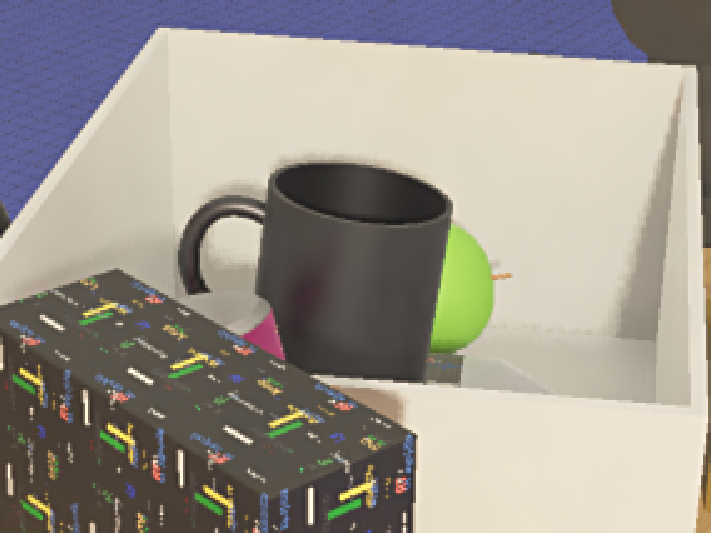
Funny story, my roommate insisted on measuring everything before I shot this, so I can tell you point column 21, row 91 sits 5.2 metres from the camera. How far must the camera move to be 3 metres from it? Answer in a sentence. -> That would be 2.2 metres.
